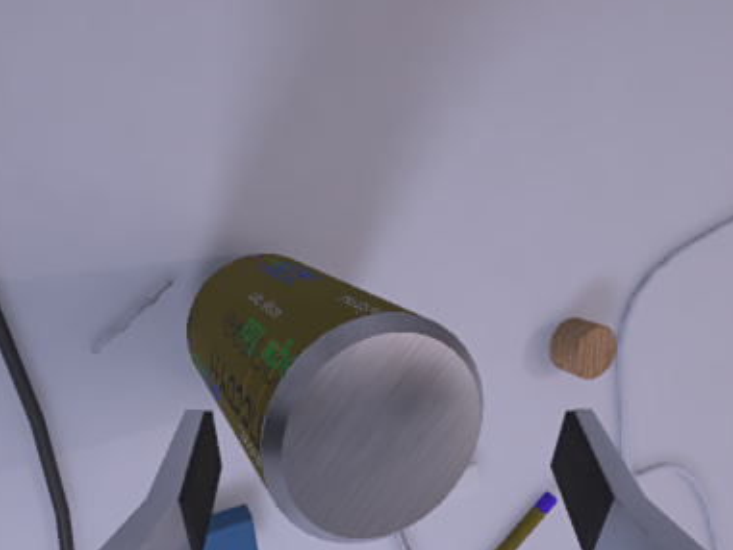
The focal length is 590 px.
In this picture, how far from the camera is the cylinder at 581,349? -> 0.317 metres
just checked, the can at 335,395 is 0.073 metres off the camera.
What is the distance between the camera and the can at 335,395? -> 0.073 metres
